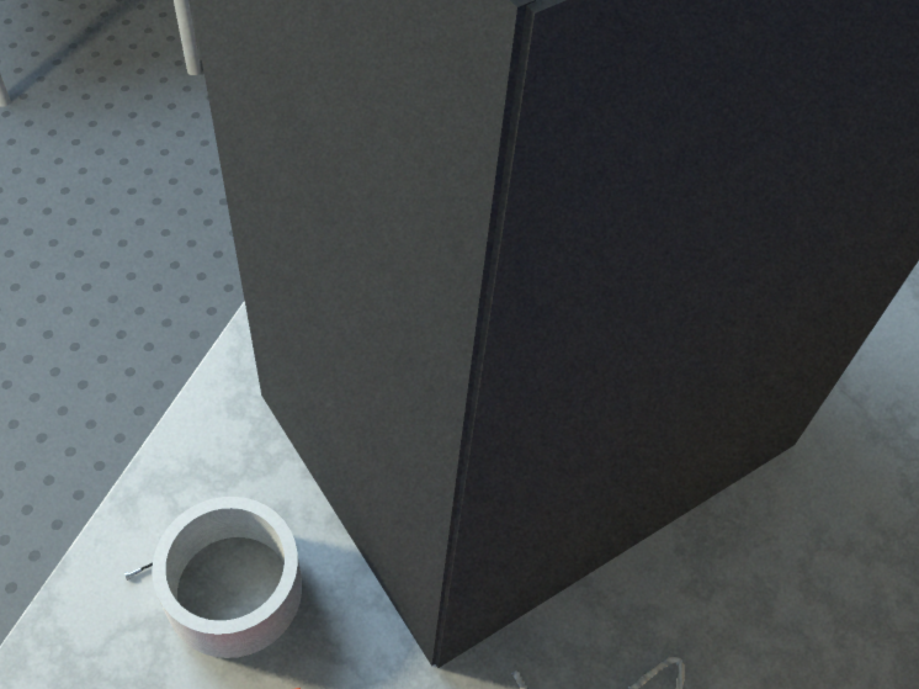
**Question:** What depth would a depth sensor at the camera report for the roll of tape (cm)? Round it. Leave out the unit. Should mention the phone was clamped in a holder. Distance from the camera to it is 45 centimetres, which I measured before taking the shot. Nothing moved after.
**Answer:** 45

